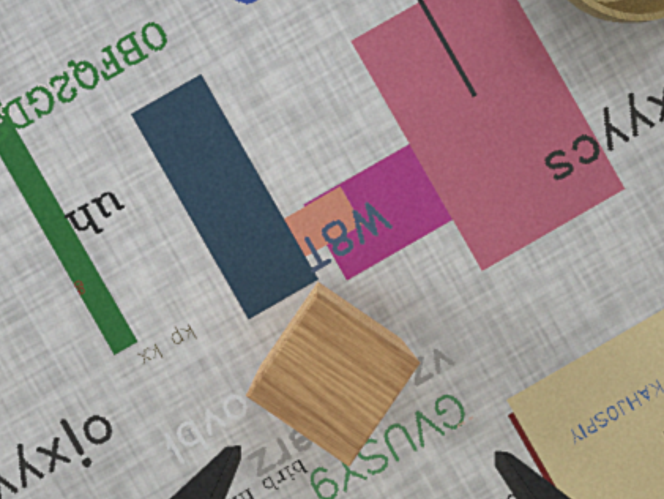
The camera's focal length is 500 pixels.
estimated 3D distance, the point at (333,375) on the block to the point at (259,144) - 11.8 cm.
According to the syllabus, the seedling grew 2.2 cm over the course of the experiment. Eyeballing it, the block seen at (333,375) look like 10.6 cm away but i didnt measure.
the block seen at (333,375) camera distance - 19.7 cm.
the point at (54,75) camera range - 24.1 cm.
